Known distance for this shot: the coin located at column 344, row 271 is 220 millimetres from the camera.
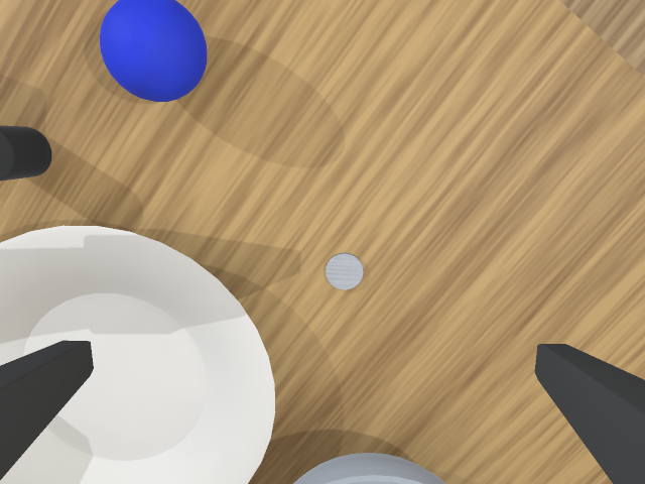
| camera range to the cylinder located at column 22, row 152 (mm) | 189 |
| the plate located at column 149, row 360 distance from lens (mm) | 229 |
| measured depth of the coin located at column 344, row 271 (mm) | 220 |
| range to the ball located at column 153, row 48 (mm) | 162 |
